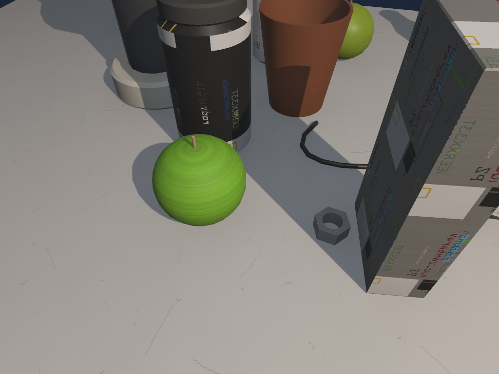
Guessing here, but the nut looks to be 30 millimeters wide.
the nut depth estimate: 292 millimeters.
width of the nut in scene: 29 millimeters.
